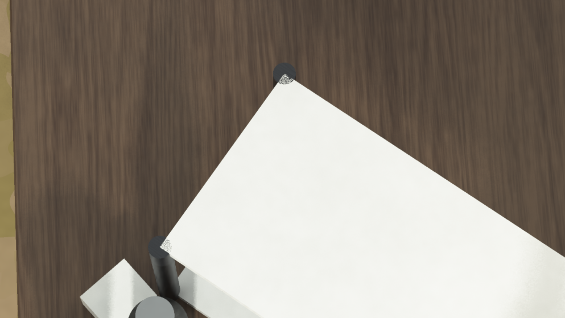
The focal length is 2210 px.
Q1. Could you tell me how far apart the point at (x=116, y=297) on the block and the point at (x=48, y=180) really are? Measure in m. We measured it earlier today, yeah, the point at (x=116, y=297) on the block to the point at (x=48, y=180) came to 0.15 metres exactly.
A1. 0.15

